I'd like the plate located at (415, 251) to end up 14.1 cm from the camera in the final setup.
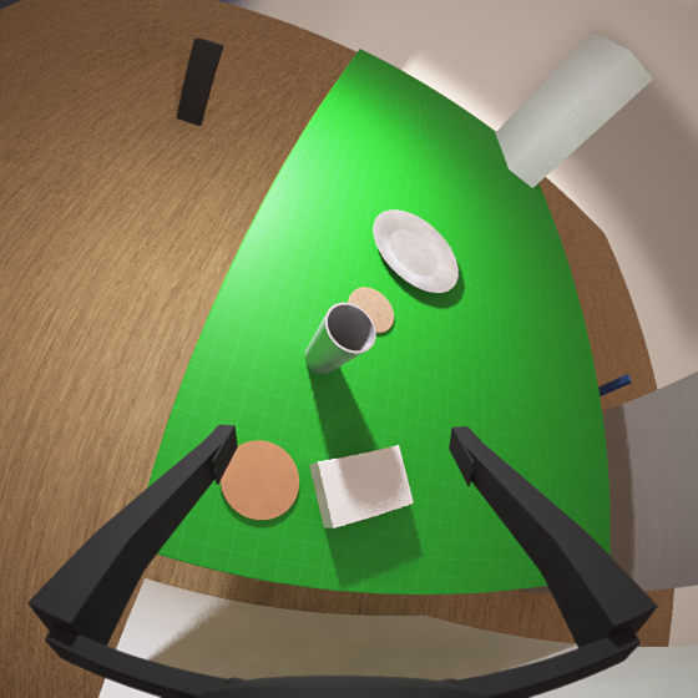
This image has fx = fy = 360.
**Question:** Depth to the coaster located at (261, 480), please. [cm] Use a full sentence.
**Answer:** The distance between the lens and the coaster located at (261, 480) is 40.6 cm.

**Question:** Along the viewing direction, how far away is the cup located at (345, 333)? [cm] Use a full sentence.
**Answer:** The range from the camera to the cup located at (345, 333) is 49.4 cm.

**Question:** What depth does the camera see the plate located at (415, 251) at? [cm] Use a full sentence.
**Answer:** The z-distance from the camera to the plate located at (415, 251) is 71.7 cm.

